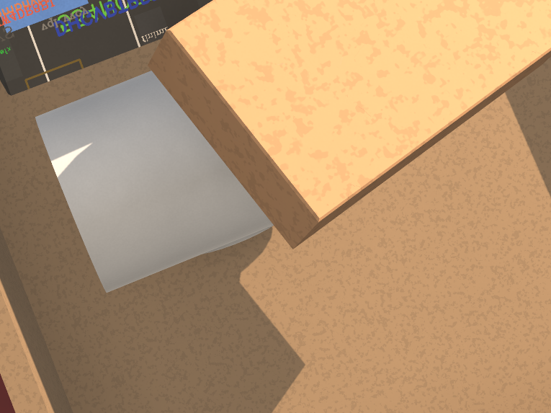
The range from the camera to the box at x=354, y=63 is 630mm.
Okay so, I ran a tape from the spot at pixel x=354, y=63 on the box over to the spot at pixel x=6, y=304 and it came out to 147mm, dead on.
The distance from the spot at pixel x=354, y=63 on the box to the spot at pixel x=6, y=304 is 147mm.
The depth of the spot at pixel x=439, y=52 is 640mm.
